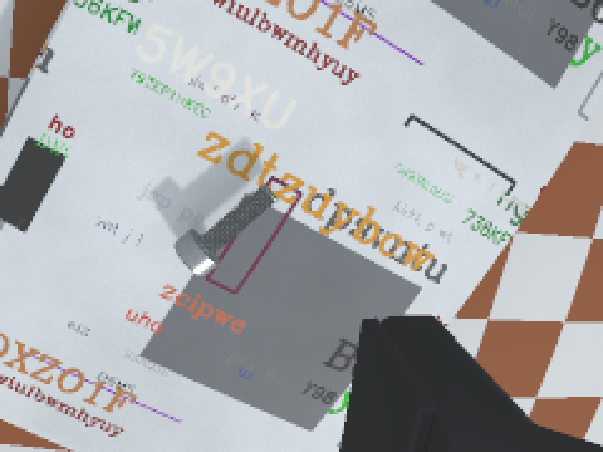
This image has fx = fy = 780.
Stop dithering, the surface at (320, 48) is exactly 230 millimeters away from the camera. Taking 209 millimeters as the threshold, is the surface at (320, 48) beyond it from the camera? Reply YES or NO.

YES

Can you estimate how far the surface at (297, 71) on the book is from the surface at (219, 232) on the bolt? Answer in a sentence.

The straight-line distance between the surface at (219, 232) on the bolt and the surface at (297, 71) on the book is 54 millimeters.

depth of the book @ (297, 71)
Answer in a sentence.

In camera coordinates, the book @ (297, 71) has a depth of 231 millimeters.

